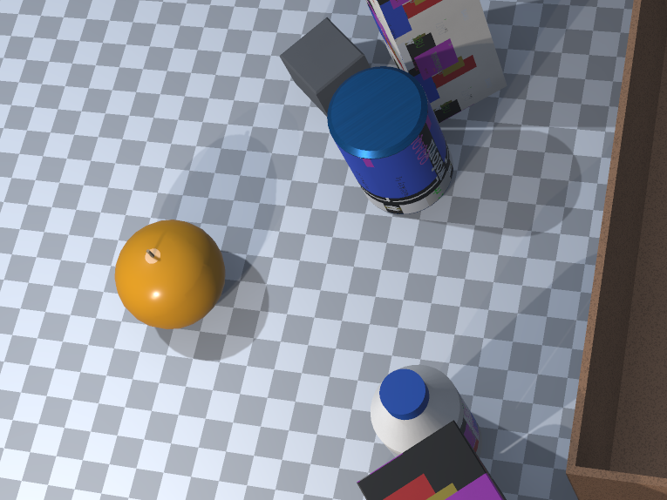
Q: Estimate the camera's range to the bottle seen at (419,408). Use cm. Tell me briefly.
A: Roughly 97.3 cm.
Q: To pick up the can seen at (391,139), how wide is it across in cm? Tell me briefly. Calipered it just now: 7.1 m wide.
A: 7.1 m can't be right. It looks like about 7.1 cm.
